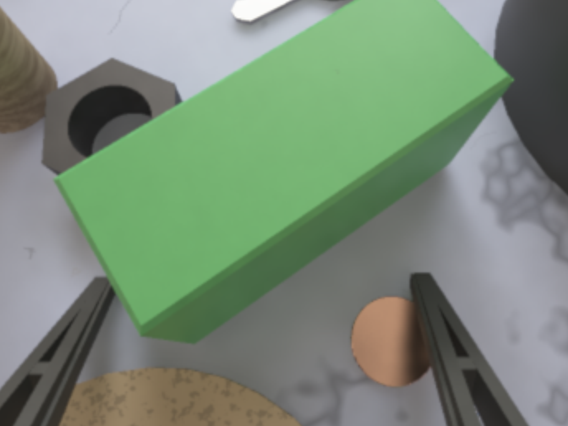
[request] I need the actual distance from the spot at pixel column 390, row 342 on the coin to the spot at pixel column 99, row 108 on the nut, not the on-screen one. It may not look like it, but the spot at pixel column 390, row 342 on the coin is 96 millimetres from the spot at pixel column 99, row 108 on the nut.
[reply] 96 millimetres.
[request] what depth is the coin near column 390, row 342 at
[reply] 132 millimetres.
